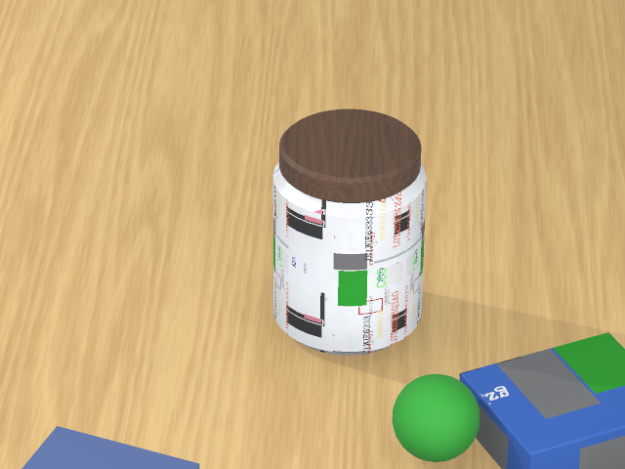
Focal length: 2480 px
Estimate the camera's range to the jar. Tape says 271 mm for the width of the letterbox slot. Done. 1239 mm.
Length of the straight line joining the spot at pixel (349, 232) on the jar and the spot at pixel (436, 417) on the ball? 111 mm.
